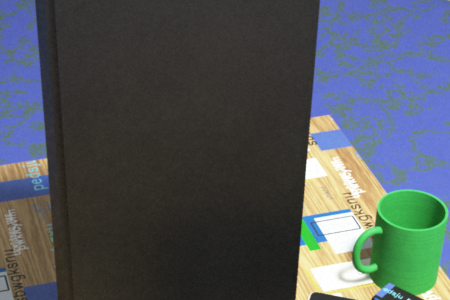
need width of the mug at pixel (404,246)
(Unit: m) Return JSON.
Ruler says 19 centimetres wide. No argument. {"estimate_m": 0.19}
